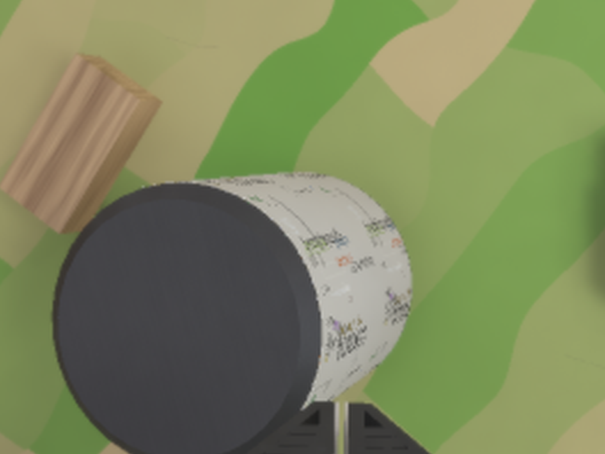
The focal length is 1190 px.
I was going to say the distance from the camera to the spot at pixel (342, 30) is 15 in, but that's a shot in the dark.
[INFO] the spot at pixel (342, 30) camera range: 15.5 in
